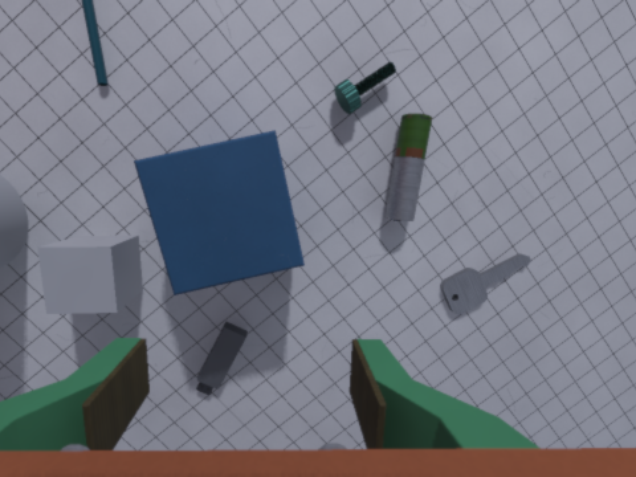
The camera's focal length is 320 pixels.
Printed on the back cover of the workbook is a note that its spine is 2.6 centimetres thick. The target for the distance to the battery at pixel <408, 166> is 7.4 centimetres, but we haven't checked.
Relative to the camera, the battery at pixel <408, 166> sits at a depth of 15.6 centimetres.
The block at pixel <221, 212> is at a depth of 11.2 centimetres.
